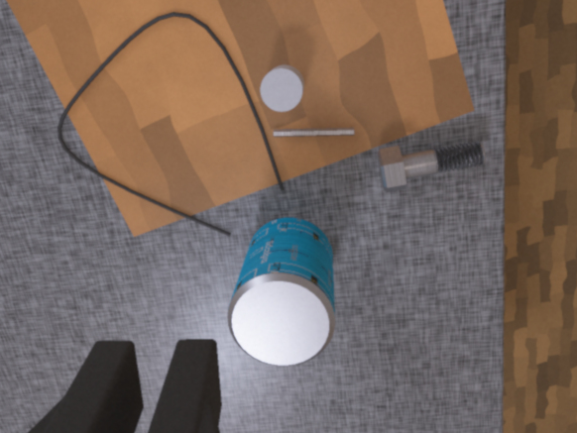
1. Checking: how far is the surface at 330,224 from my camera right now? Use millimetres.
about 429 mm
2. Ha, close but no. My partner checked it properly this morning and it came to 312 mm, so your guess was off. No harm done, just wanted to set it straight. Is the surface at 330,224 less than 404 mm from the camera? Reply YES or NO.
YES
